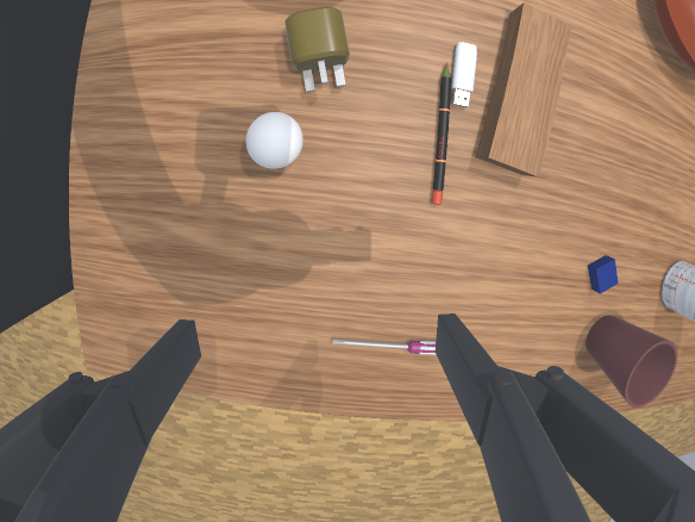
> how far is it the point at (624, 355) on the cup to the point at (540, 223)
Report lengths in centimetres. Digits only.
13.7
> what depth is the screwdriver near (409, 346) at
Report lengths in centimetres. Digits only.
30.2
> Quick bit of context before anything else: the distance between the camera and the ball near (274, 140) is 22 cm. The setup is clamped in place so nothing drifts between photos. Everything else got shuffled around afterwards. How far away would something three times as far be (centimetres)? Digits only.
66
